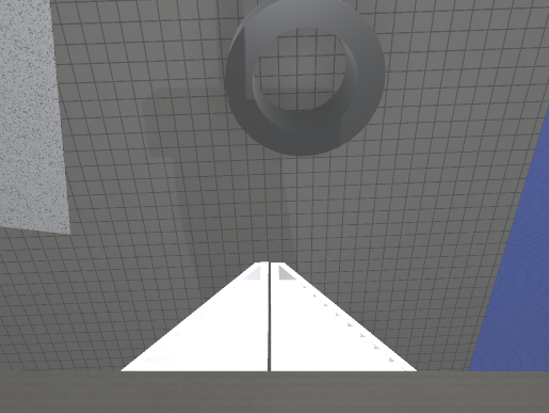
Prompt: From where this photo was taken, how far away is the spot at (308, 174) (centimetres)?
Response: 40.1 cm

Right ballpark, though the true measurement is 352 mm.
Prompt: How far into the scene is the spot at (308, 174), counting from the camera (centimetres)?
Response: 35.2 cm

